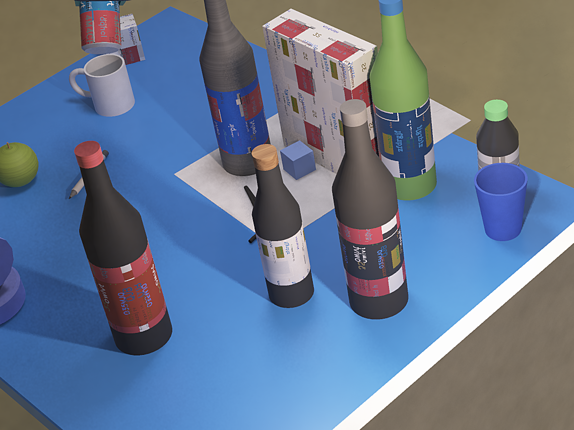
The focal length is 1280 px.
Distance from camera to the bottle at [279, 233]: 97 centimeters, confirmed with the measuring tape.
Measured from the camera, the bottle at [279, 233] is 97 centimeters away.
